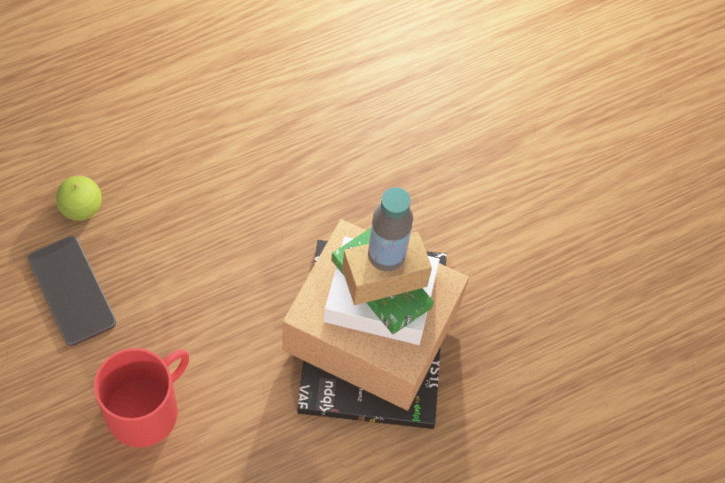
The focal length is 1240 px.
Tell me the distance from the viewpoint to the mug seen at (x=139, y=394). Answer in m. 1.55
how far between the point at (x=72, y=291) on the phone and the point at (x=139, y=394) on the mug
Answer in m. 0.17
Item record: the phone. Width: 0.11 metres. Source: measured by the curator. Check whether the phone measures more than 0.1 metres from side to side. Yes.
